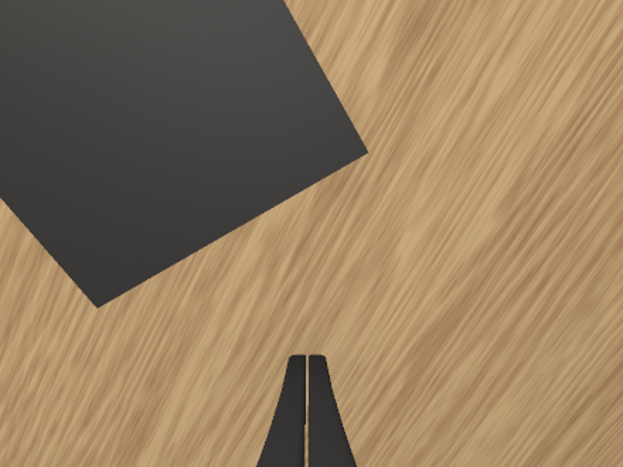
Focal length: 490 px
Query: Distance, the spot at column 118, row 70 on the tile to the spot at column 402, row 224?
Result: 0.079m
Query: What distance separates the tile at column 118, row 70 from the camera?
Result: 0.111m
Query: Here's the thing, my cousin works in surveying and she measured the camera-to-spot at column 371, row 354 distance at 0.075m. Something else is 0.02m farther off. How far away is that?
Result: 0.095m
